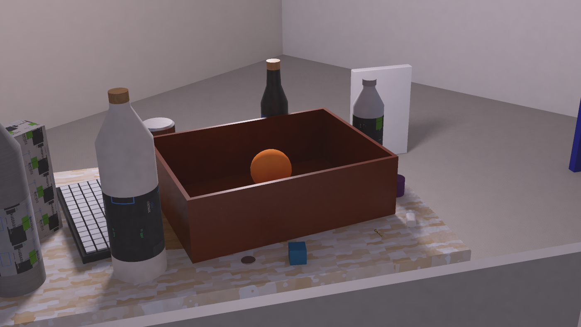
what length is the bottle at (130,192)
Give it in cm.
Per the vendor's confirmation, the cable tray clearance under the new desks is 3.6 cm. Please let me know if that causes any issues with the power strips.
31.7 cm
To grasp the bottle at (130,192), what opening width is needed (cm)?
8.6 cm
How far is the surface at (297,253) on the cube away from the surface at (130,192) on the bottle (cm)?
29.2 cm
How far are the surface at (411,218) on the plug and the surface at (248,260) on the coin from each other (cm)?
31.5 cm
